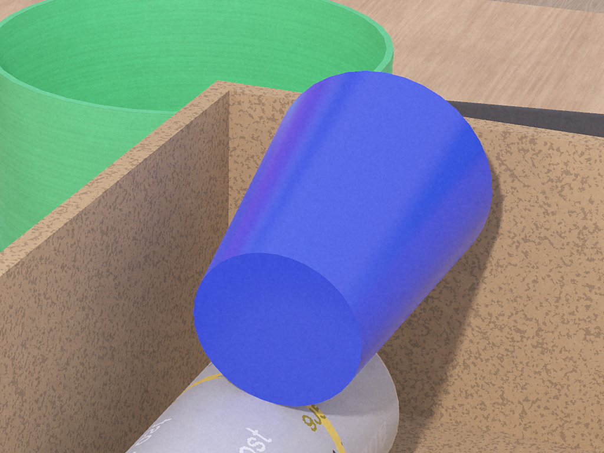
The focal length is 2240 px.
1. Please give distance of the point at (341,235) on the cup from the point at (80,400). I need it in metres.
0.109
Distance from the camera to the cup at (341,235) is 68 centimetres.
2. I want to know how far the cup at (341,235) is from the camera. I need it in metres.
0.68
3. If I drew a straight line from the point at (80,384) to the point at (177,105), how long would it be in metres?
0.321
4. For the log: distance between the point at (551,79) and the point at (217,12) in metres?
0.24
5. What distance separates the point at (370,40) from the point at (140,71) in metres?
0.117
